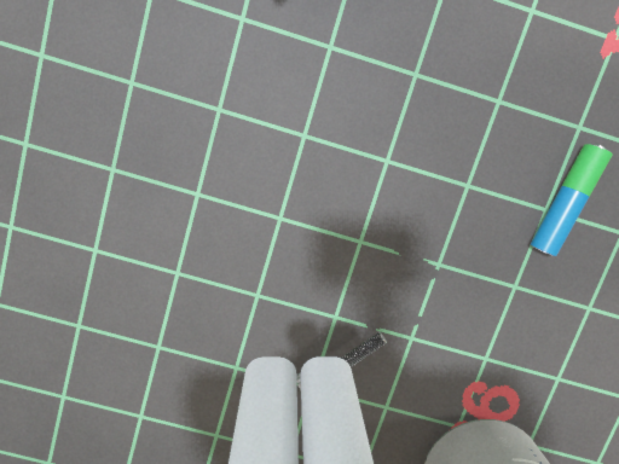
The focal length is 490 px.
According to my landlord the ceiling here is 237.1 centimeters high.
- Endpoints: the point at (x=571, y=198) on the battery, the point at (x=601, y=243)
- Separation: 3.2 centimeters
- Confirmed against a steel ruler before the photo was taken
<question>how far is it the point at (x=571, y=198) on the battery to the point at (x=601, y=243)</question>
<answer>3.2 centimeters</answer>
